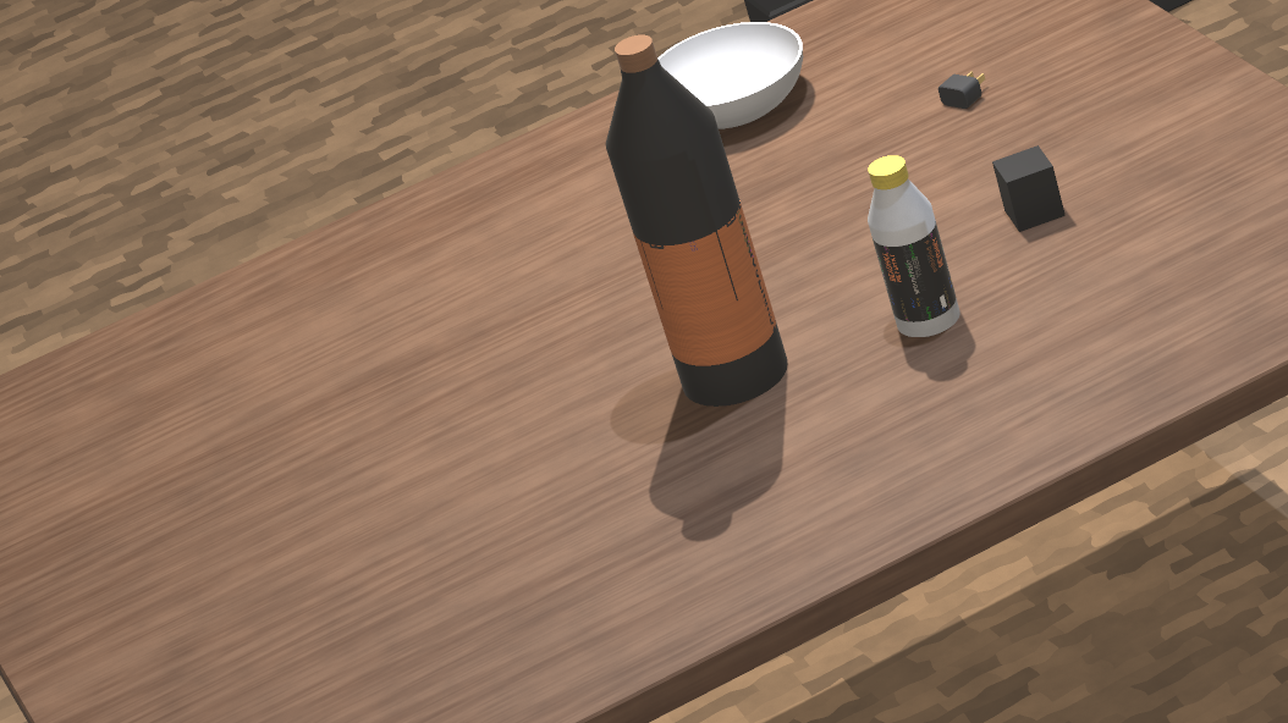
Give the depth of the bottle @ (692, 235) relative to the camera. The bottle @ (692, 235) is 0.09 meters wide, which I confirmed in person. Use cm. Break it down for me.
Real size ≈ 9.0 cm (from the question)
Edge pixels: (633, 235), (740, 203)
Size in the image = √((740 − 633)² + (235 − 203)²) = 112 px
Focal length ≈ 3870 px
Distance from the camera = focal length × real size ÷ size in the image = 3870 × 9.0 ÷ 112 = 311.0 cm
